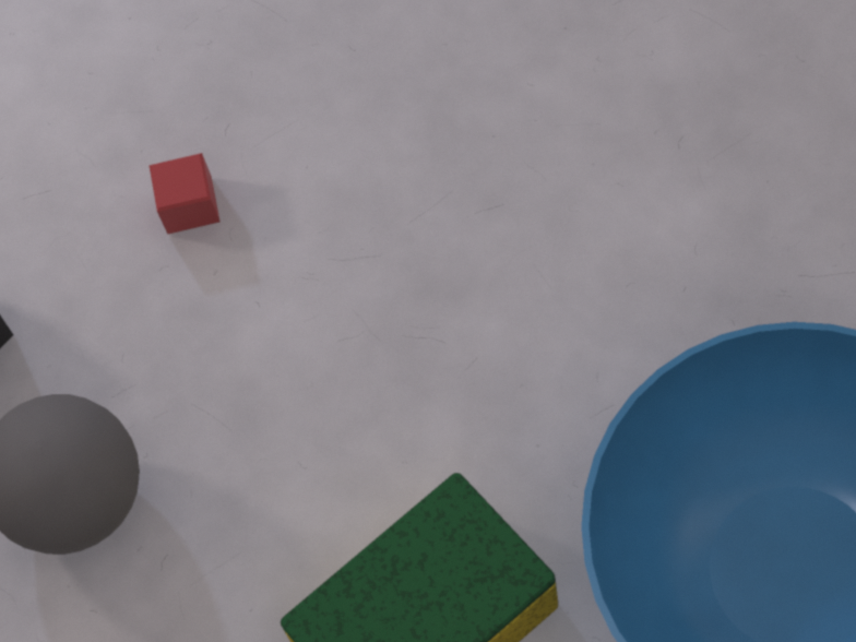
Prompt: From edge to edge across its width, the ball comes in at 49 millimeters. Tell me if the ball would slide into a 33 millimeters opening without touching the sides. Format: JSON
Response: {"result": false}

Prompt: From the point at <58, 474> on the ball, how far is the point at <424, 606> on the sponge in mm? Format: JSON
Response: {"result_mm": 118}

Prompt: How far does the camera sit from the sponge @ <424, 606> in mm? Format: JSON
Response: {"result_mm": 603}

